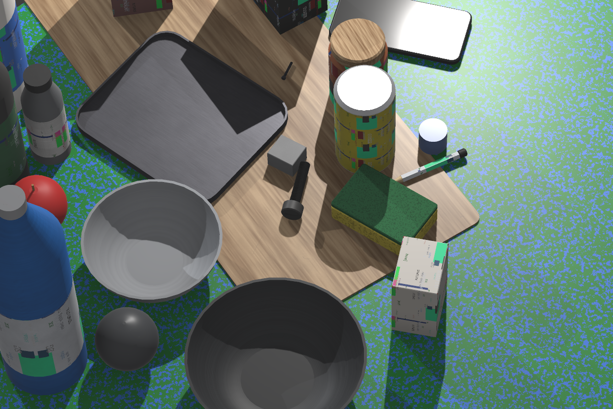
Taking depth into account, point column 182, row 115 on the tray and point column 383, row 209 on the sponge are 0.3 meters apart.
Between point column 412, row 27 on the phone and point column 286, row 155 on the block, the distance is 0.2 meters.
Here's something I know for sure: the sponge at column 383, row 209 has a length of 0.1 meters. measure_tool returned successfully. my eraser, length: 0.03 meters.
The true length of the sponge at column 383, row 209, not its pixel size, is 0.1 meters.
